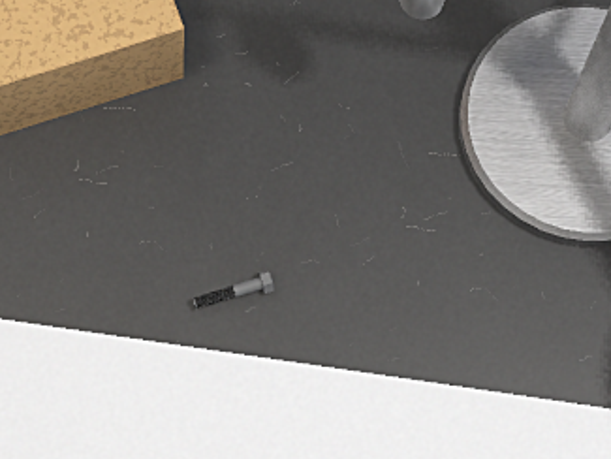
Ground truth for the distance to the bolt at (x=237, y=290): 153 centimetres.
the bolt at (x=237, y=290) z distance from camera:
153 centimetres
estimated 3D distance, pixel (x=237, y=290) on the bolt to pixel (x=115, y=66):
16 centimetres
